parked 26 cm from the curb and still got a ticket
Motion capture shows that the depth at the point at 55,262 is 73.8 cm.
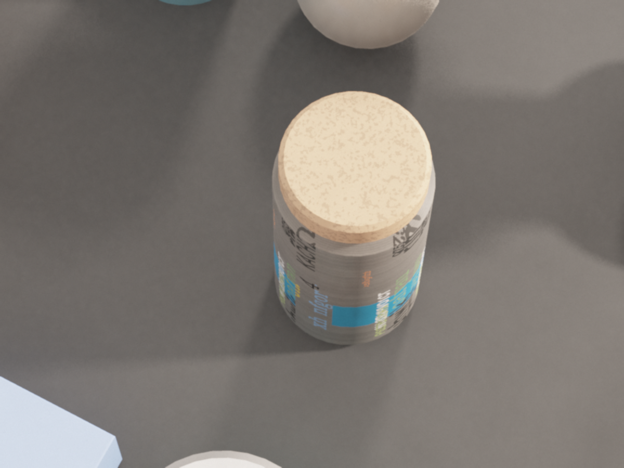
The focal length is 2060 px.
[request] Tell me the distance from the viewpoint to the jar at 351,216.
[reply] 62.5 cm.
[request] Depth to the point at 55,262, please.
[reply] 73.8 cm.
